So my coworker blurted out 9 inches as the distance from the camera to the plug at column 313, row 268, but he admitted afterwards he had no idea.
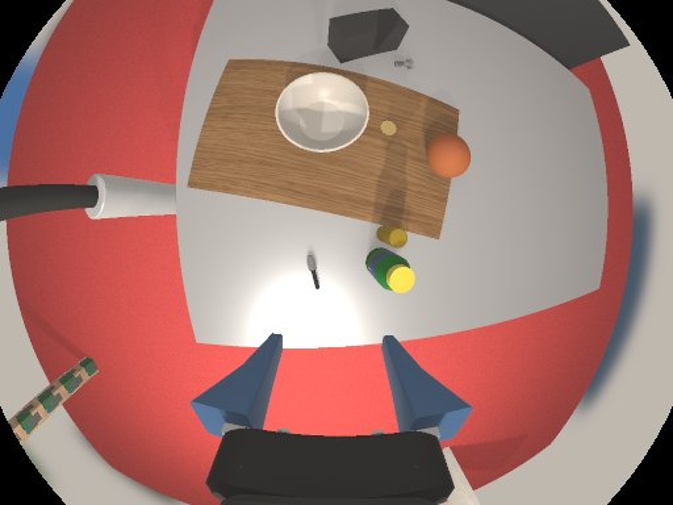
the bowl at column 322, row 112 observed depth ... 11.5 inches
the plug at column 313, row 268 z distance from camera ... 12.6 inches
